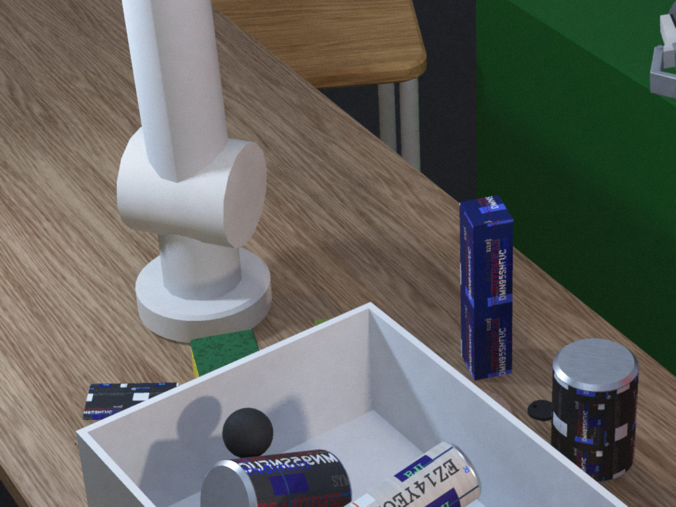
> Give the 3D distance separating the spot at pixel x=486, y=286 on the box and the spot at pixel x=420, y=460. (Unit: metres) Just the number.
0.28
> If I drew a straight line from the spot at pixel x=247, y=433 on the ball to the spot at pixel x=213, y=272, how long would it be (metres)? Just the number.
0.32
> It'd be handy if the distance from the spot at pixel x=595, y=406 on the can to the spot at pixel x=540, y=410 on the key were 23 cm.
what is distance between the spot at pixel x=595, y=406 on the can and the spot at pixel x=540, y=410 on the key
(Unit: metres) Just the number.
0.14
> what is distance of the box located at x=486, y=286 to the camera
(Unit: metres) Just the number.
1.71
